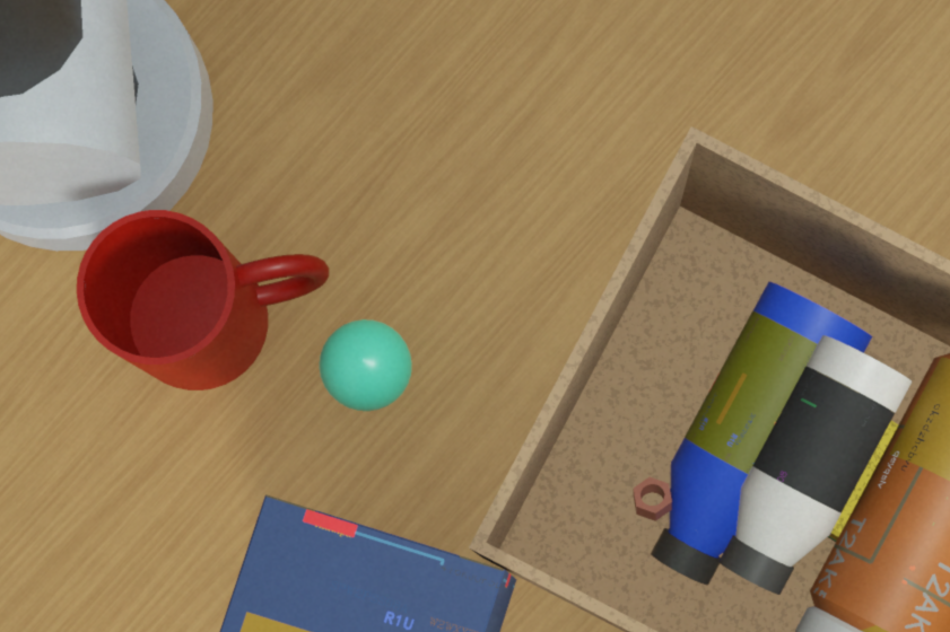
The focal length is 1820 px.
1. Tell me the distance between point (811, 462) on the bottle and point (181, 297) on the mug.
About 32 centimetres.
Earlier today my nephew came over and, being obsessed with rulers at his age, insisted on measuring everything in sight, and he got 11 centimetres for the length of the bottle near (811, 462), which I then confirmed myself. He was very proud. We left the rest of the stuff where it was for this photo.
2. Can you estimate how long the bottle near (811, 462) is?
It's 11 centimetres.
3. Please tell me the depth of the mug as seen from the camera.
The camera is 89 centimetres from the mug.
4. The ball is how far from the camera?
It's 85.2 centimetres away.
